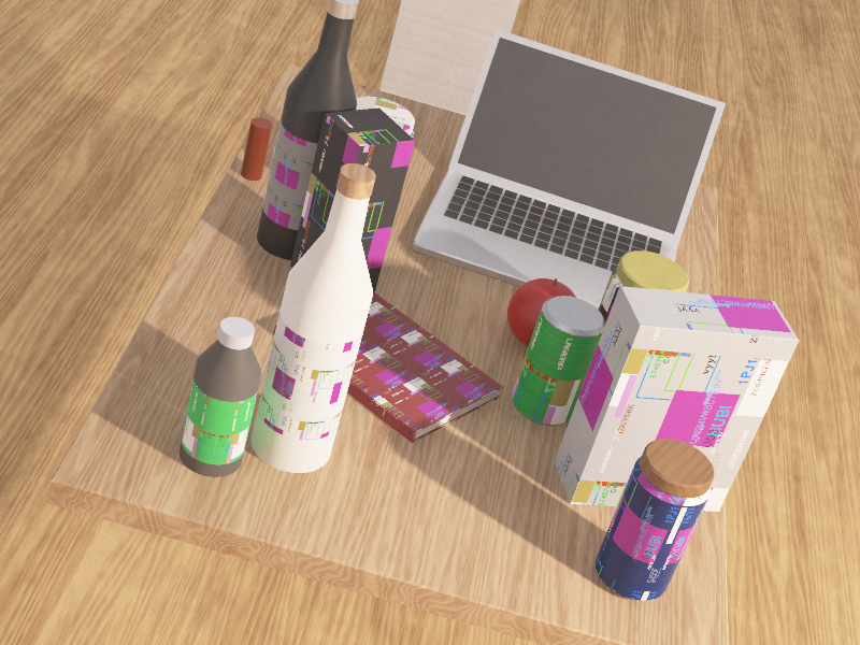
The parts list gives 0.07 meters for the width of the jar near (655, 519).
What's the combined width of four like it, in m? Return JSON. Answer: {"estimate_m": 0.28}
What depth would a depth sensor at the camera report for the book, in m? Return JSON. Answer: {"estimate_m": 1.63}
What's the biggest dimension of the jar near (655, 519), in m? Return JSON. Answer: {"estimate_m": 0.16}
